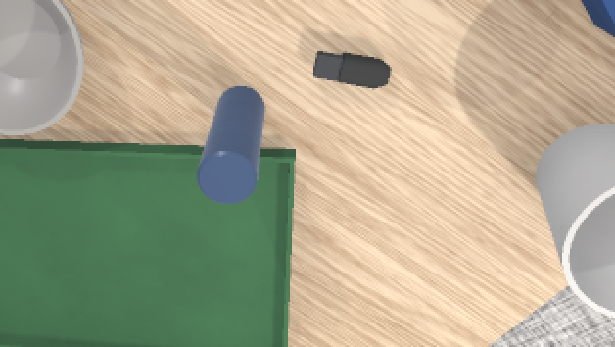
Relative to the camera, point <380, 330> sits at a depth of 0.446 meters.
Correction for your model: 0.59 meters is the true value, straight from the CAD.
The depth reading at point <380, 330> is 0.59 meters.
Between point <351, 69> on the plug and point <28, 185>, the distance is 0.288 meters.
